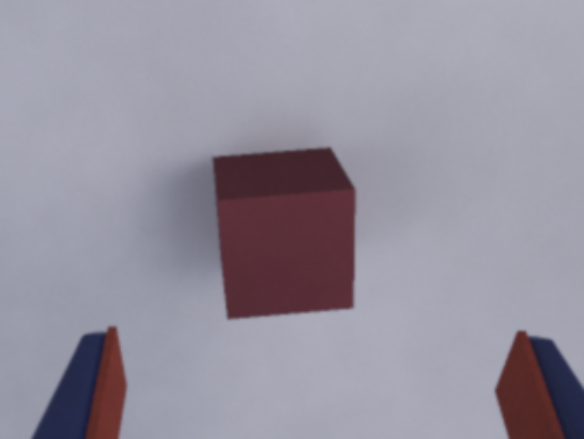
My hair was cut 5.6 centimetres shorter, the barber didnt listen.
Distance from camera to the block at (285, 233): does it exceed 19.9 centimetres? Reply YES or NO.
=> NO
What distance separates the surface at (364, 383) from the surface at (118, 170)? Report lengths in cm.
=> Just about 9.7 centimetres.
